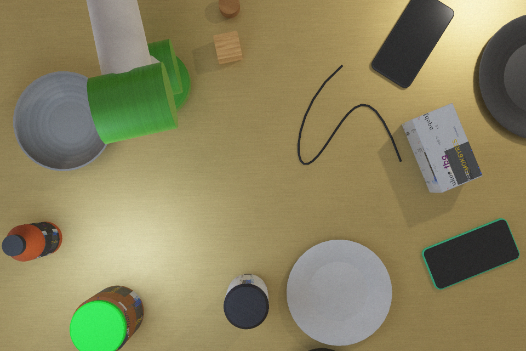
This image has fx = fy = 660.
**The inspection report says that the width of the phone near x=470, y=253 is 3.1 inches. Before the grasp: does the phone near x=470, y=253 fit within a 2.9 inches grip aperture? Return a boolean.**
False

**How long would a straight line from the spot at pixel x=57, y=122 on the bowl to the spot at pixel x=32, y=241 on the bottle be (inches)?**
~9.5 inches.

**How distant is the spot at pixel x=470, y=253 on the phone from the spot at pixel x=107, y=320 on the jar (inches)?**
~25.4 inches.

